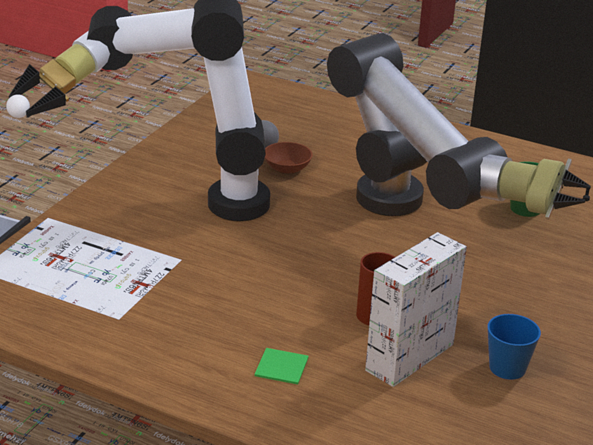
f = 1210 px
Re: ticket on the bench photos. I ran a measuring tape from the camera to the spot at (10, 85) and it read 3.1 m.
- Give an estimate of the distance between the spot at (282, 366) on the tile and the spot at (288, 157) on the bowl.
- roughly 0.5 m
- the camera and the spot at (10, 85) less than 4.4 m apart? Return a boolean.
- true
